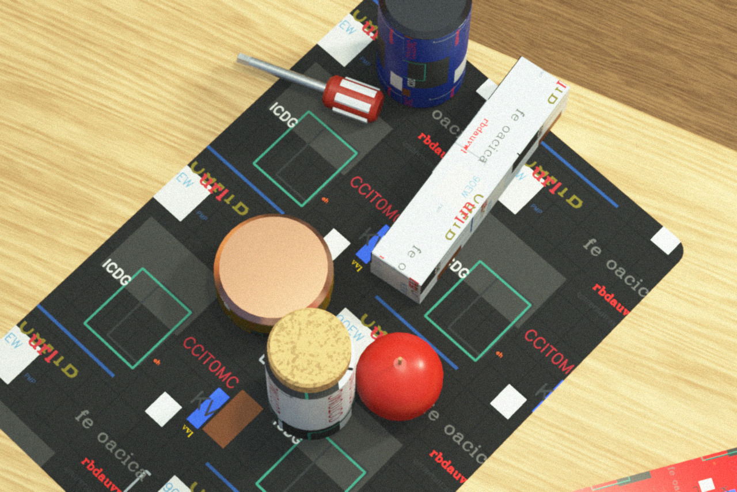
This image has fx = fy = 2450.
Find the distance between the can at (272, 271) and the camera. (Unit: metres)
1.73 meters

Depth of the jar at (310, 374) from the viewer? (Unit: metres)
1.62 meters

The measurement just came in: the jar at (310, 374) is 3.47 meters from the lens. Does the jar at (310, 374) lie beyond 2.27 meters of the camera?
yes

